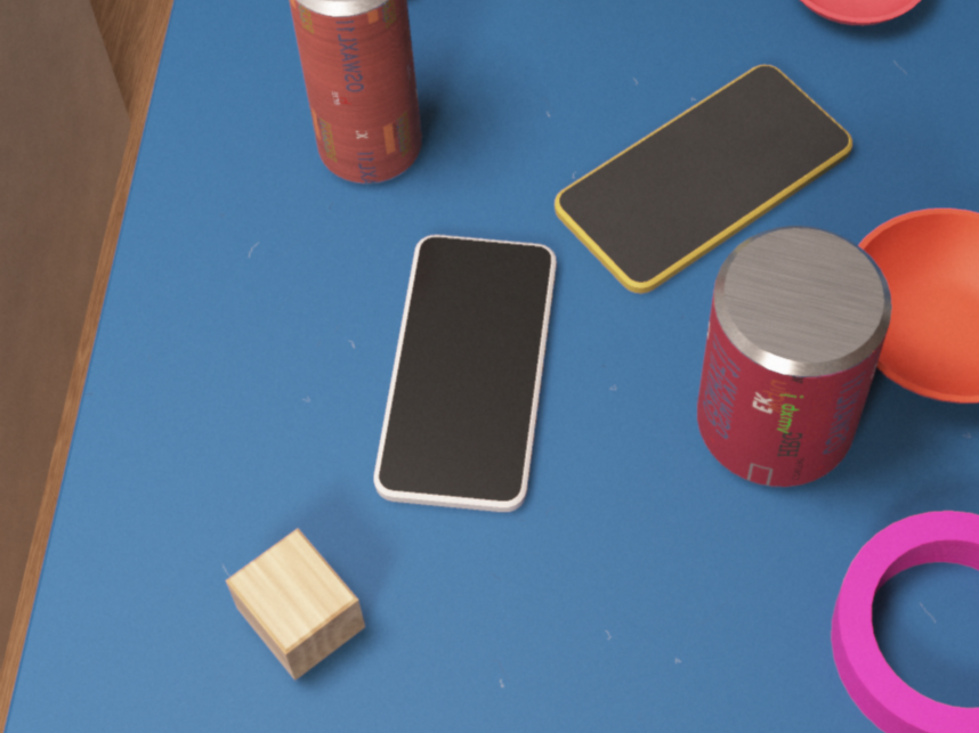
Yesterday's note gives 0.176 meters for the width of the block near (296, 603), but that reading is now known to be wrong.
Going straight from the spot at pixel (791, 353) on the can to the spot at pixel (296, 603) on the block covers 0.23 meters.
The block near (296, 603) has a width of 0.04 meters.
